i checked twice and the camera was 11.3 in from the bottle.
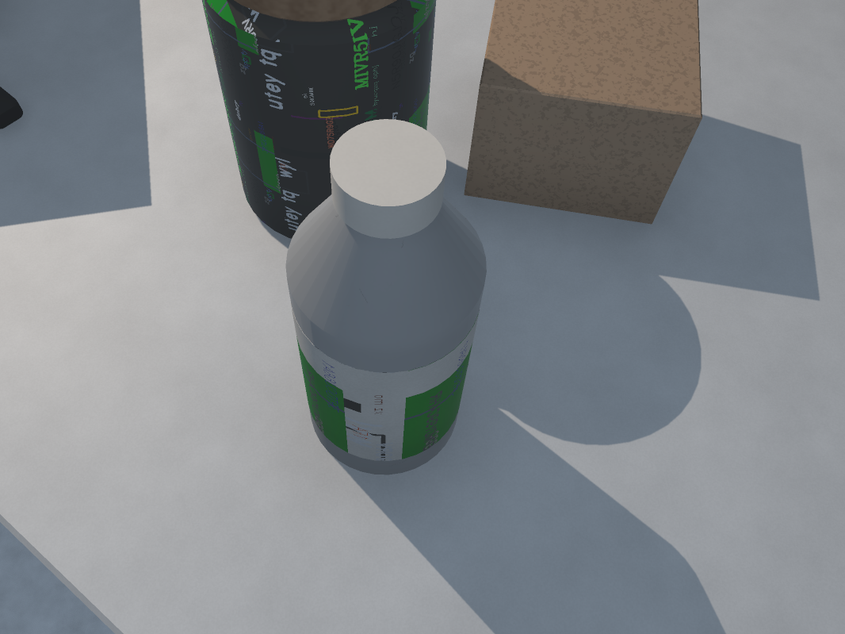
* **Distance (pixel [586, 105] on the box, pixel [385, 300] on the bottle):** 8.3 in
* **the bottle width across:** 3 in
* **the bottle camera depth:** 11.3 in
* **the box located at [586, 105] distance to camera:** 16.9 in
